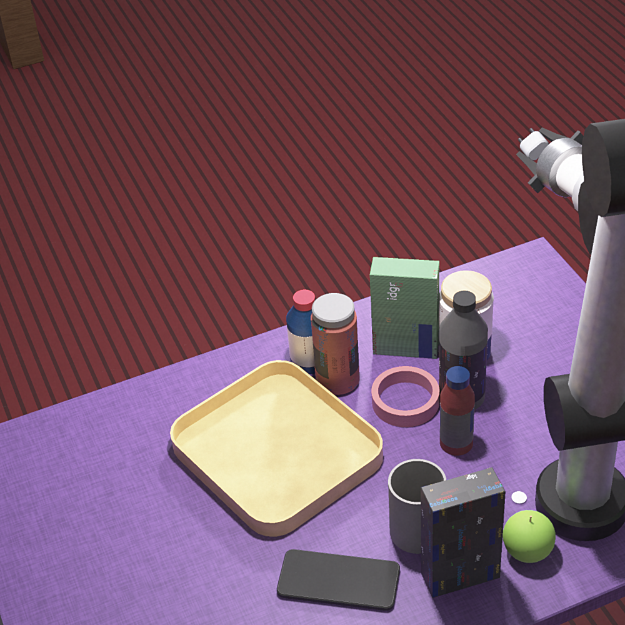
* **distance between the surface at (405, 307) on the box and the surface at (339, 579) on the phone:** 41 centimetres
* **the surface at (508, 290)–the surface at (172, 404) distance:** 54 centimetres
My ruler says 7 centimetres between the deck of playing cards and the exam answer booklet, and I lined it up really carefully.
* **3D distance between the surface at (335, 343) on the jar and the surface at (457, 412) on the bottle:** 19 centimetres
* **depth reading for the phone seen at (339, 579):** 164 centimetres
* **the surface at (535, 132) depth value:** 168 centimetres
